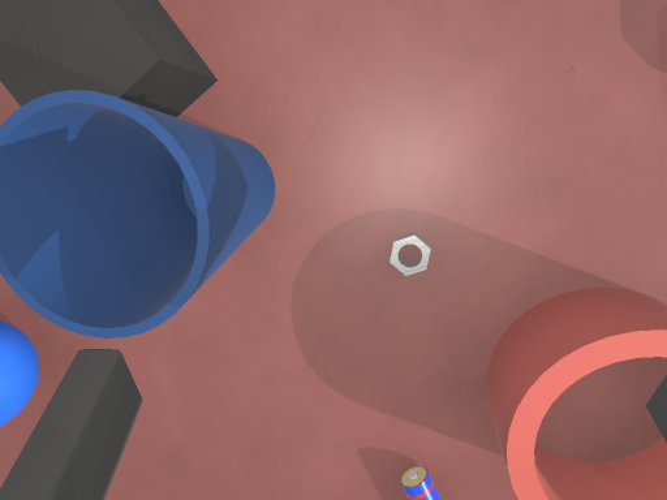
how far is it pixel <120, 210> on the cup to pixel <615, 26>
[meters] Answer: Around 0.201 m.
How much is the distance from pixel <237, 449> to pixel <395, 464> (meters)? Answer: Approximately 0.082 m.
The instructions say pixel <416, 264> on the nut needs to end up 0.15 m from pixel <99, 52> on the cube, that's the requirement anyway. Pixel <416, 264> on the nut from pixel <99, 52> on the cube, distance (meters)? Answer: Roughly 0.144 m.
